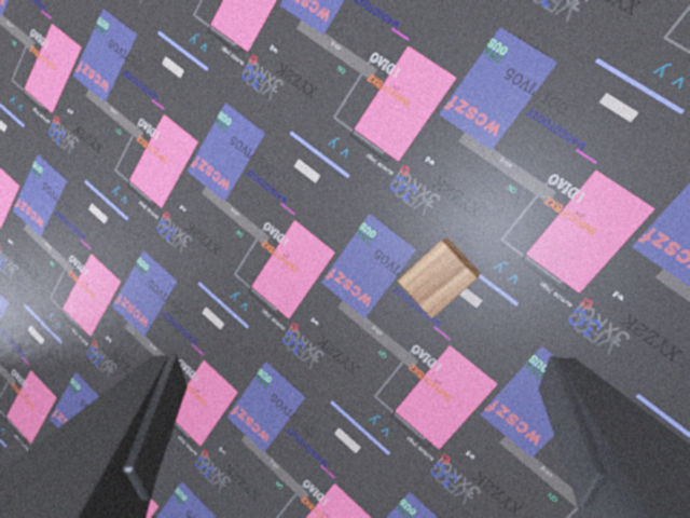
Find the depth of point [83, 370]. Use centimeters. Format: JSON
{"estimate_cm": 58.7}
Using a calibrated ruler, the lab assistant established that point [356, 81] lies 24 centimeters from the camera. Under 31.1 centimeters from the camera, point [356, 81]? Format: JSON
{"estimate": true}
